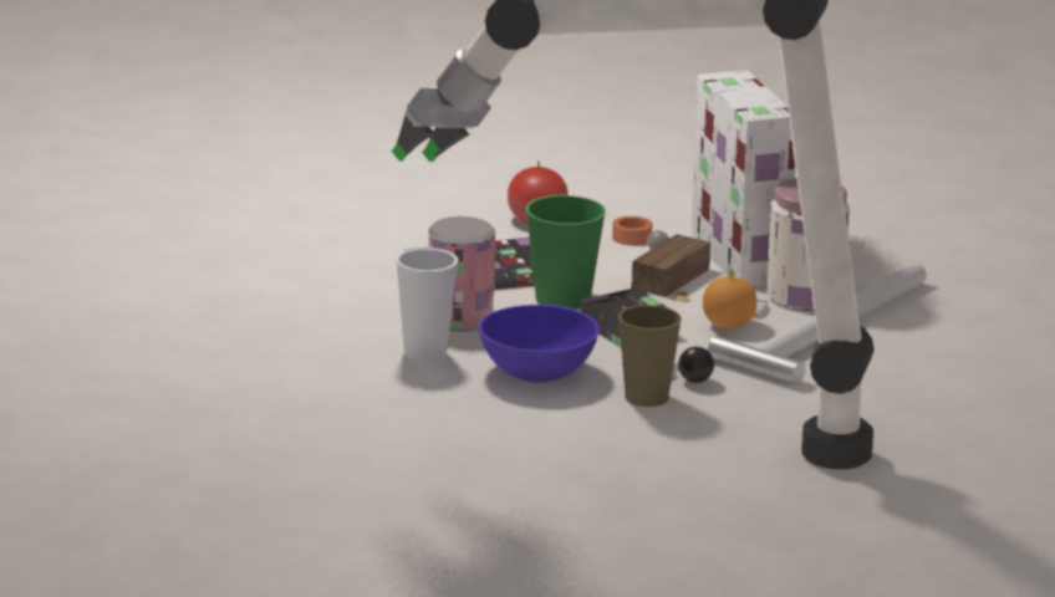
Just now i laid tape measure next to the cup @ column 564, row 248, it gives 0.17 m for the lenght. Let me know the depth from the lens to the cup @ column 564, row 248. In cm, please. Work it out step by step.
Physical size ≈ 17.0 cm (from the question)
Edges: (552, 303), (568, 196)
Size in pixels = √((568 − 552)² + (303 − 196)²) = 108 px
Focal length ≈ 4570 px
Distance from the camera = focal length × physical size ÷ size in pixels = 4570 × 17.0 ÷ 108 = 719.4 cm
